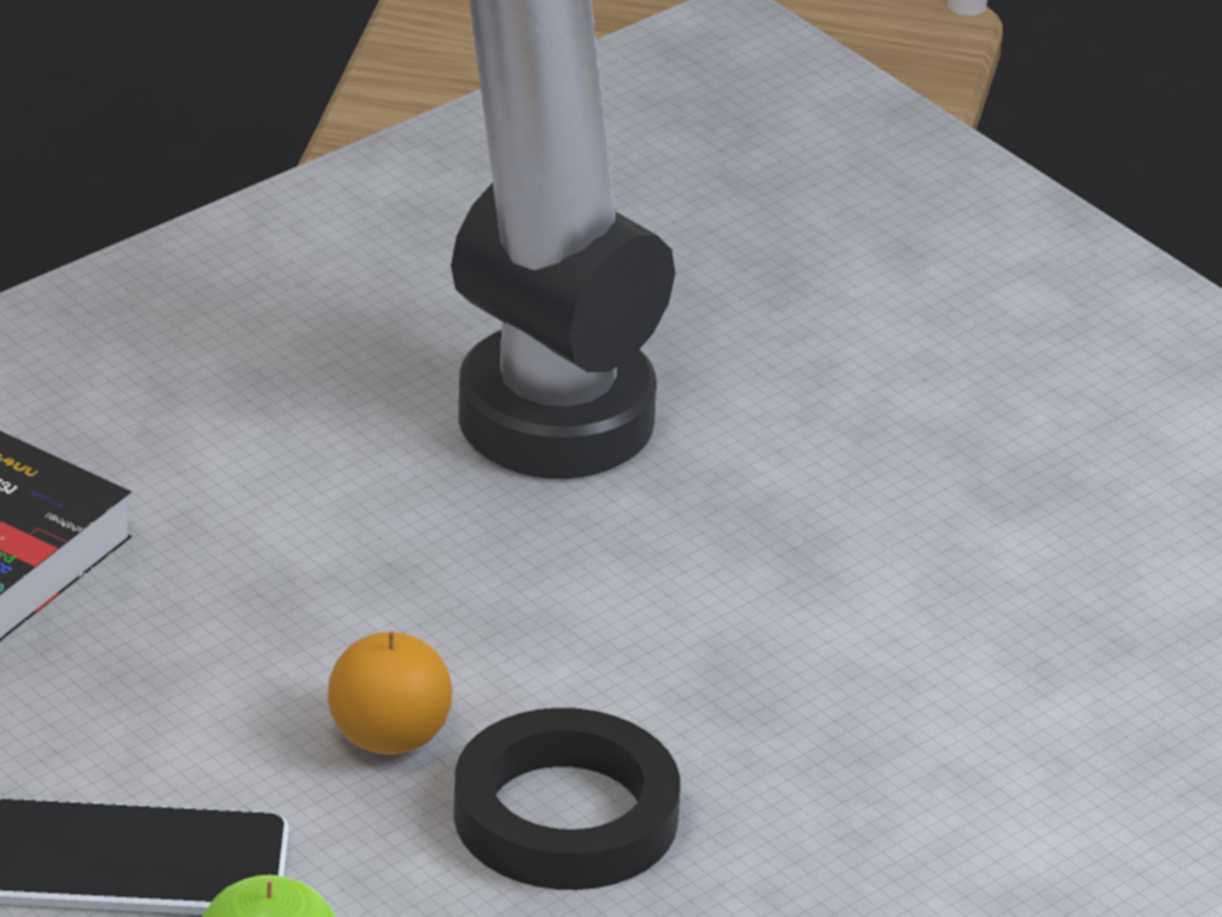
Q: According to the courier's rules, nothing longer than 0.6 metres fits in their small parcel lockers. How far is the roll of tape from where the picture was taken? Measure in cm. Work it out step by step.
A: Real size ≈ 11.2 cm
Edges: (454, 795), (679, 802)
Size in pixels = √((679 - 454)² + (802 - 795)²) = 225 px
Focal length ≈ 5710 px
Distance = focal length · real size / size in pixels = 5710 · 11.2 / 225 = 284.2 cm
